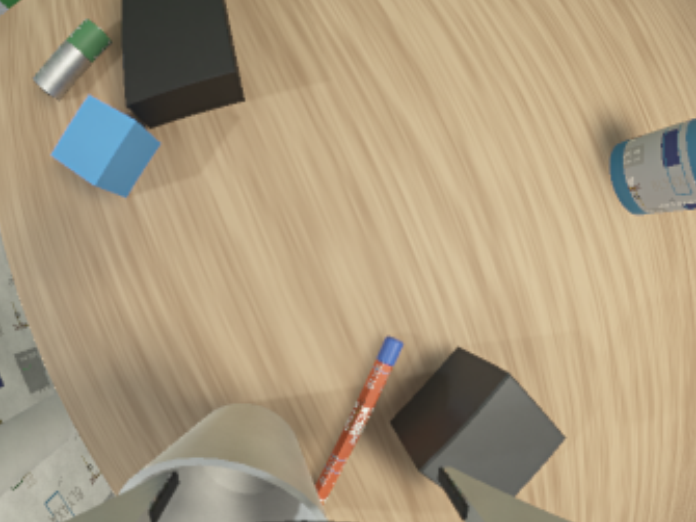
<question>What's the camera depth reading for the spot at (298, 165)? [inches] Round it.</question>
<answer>It's about 8 in away.</answer>
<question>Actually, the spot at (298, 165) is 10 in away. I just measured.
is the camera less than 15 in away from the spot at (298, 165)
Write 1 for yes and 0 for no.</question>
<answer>1</answer>
